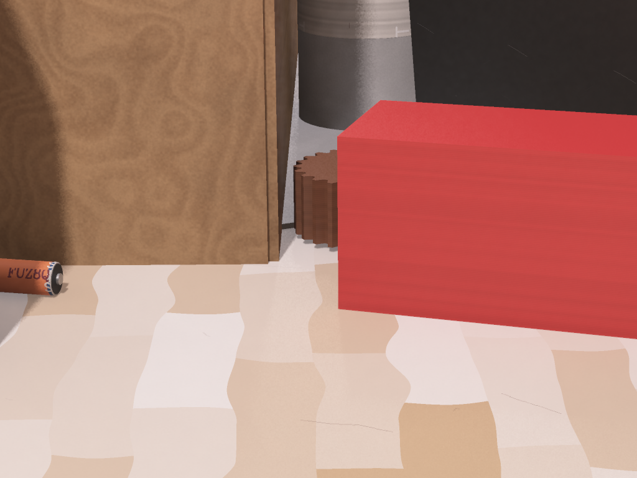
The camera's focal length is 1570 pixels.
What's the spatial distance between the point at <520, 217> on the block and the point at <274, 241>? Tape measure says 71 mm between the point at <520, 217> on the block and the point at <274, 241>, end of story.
71 mm
